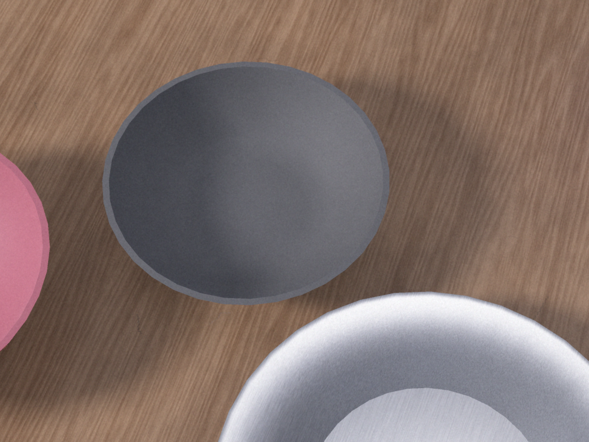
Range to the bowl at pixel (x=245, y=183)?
0.548 m
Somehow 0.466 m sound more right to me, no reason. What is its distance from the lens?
0.548 m
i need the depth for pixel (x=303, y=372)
0.488 m
